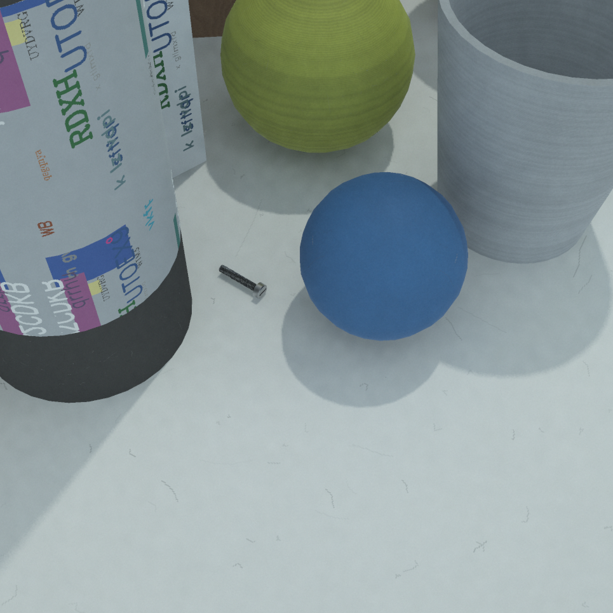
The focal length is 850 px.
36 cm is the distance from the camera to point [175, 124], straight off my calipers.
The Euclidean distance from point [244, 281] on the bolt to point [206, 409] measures 6 cm.
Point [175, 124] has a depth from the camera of 36 cm.
